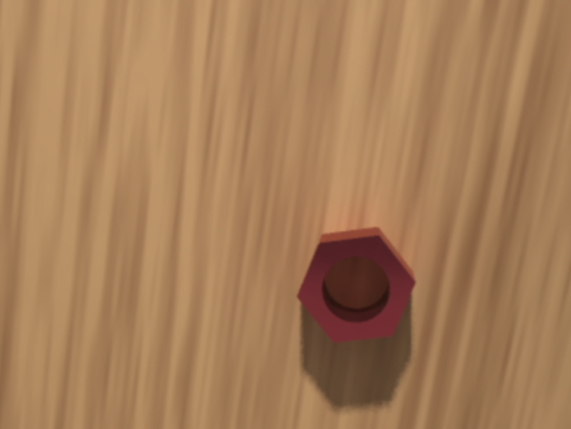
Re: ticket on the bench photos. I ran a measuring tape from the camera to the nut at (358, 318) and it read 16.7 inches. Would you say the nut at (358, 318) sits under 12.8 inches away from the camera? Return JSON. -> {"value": false}
